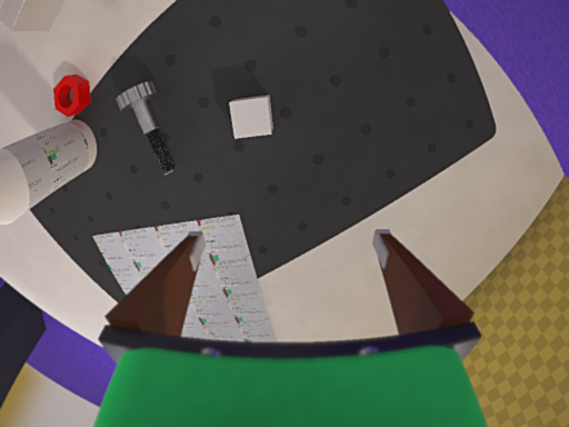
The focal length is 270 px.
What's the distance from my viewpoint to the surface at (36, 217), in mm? The surface at (36, 217) sits about 284 mm away.
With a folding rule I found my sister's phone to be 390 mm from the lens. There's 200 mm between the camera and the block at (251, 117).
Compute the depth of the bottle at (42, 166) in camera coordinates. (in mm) Depth: 160 mm.
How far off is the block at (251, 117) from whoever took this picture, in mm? 200 mm.
